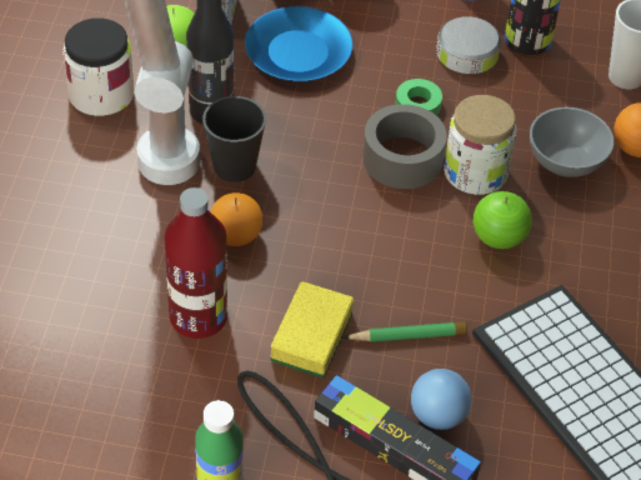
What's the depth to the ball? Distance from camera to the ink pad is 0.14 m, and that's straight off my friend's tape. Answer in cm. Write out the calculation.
Real size ≈ 6.5 cm
Endpoints: (411, 399), (471, 399)
Apparent size = 471 - 411 = 60 px
Focal length ≈ 1520 px
Depth = focal length · real size / apparent size = 1520 · 6.5 / 60 = 164.7 cm
